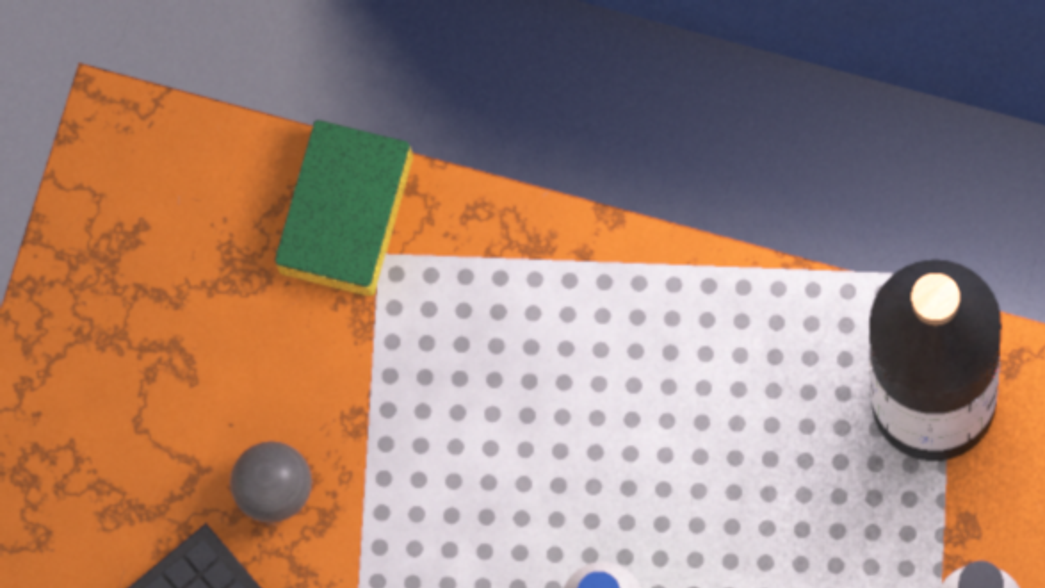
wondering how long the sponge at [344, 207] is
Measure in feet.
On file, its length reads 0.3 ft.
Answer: 0.3
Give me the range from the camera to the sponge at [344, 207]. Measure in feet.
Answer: 10.6
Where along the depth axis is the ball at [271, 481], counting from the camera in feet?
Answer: 10.5
